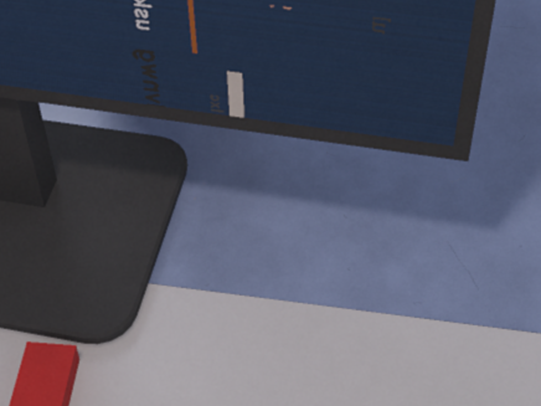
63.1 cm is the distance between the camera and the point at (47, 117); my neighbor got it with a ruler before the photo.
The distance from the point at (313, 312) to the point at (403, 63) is 15.4 cm.
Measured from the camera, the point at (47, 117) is 63.1 cm away.
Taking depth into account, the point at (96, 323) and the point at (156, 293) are 3.7 cm apart.
